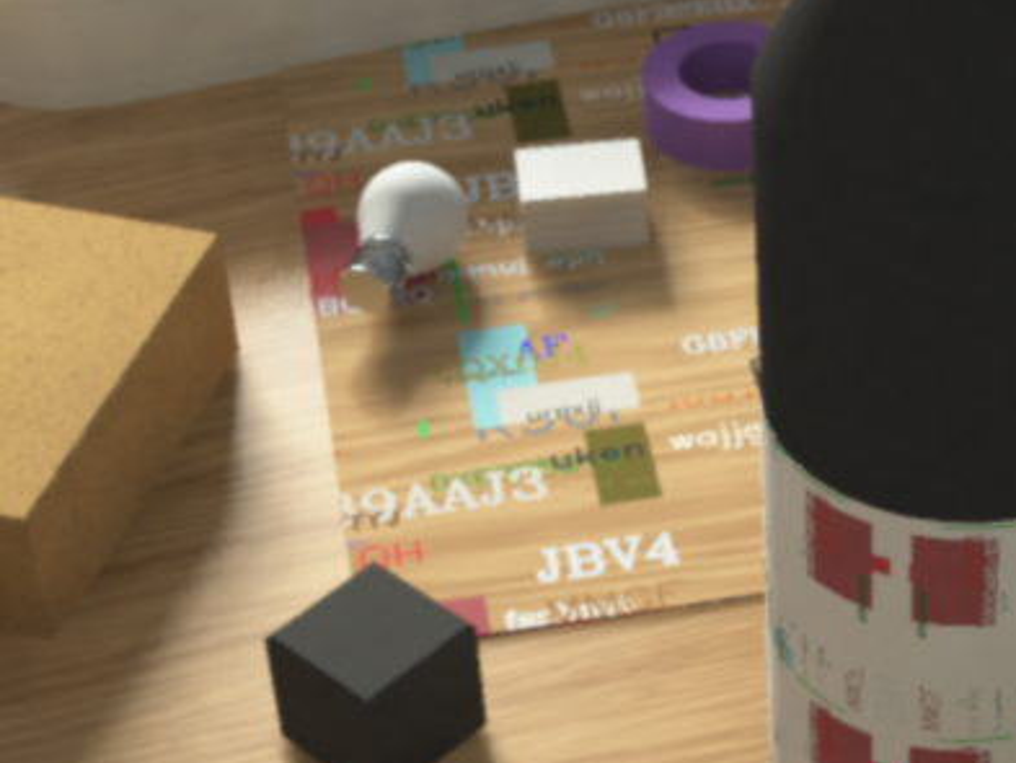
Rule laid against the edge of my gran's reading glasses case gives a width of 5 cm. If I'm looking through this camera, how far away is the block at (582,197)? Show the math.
True size: about 3.7 cm
Opposite edges: (520, 203), (643, 191)
Size in the image = sqrt((643 - 520)^2 + (203 - 191)^2) = 124 px
Focal length: about 3250 px
Distance = focal length * true size / size in the image = 3250 * 3.7 / 124 = 97.0 cm
